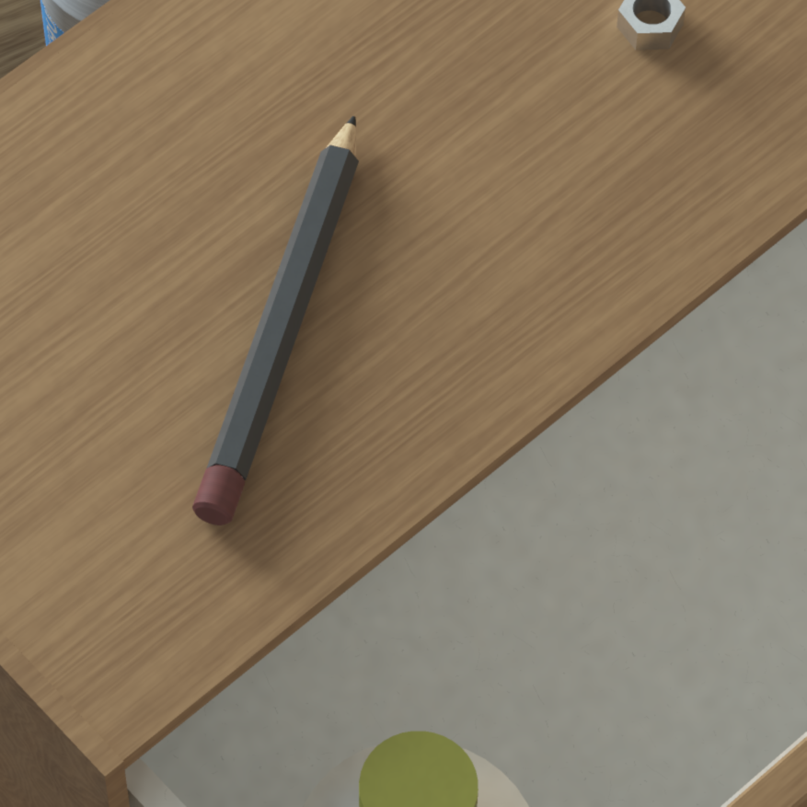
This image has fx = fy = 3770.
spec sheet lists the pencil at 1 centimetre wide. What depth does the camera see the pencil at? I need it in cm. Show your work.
Real span = 1.0 cm (given)
Edge pixels: (262, 313), (299, 326)
Span in the image = √((299 - 262)² + (326 - 313)²) = 39 px
Depth = focal length · real span / span in the image = 3770 · 1.0 / 39 = 96.7 cm
